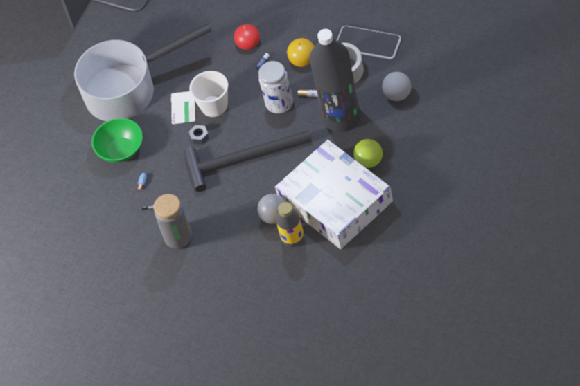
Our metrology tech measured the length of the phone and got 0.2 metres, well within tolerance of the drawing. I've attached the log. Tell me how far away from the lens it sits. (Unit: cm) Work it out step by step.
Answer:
True size ≈ 20.0 cm (your figure)
Opposite edges: (338, 37), (397, 48)
Size in the image = √((397 - 338)² + (48 - 37)²) = 60 px
Focal length ≈ 2110 px
Distance from the camera = focal length × true size / size in the image = 2110 × 20.0 / 60 = 703.3 cm
